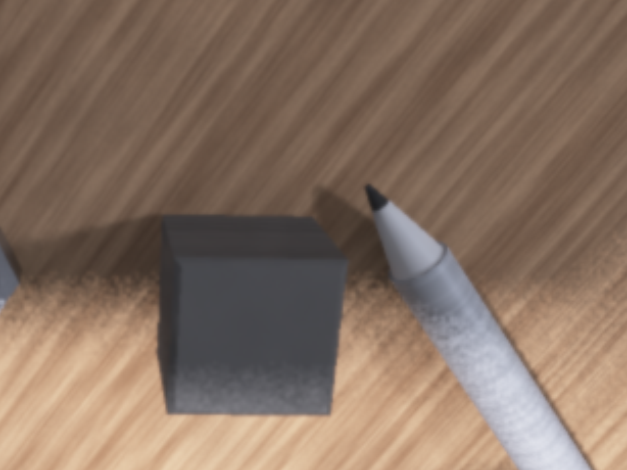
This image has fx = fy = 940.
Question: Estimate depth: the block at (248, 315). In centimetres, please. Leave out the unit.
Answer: 15.4

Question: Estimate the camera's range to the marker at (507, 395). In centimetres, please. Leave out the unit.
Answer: 18.8

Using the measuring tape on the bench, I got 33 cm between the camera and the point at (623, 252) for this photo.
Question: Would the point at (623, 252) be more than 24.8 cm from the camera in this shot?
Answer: Yes.

